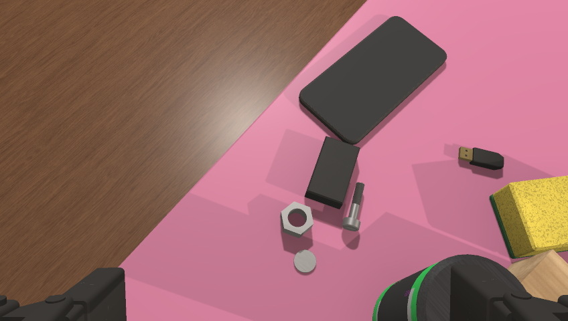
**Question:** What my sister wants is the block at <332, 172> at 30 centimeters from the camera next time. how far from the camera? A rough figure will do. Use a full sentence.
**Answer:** The camera sees the block at <332, 172> at a depth of 39 centimeters.

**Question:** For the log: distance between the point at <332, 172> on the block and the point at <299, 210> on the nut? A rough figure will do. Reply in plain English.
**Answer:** Straight-line distance, the point at <332, 172> on the block to the point at <299, 210> on the nut: 4 centimeters.

